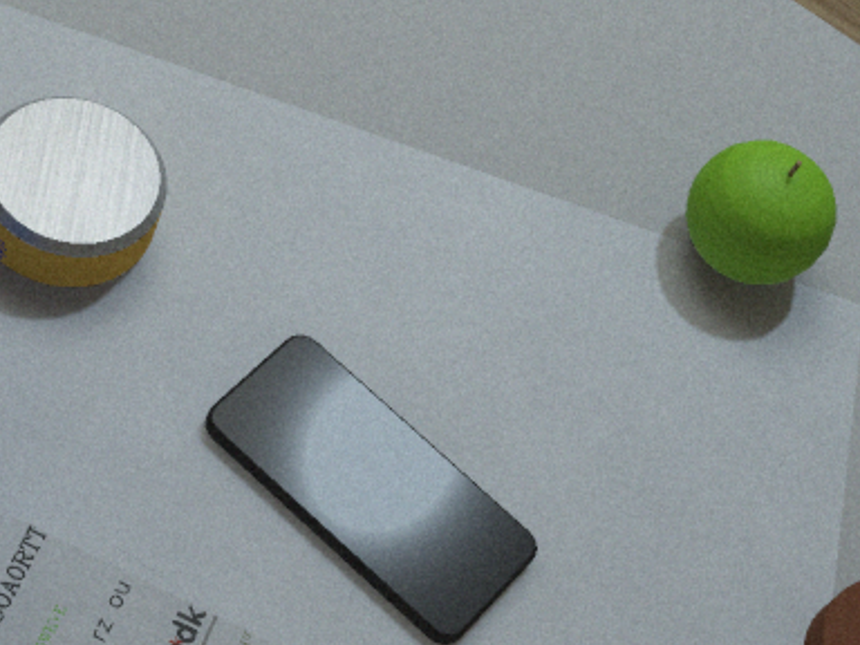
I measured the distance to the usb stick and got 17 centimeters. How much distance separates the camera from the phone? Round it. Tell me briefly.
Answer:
That's 92 centimeters.
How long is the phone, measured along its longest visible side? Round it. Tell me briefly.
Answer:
Approximately 14 centimeters.
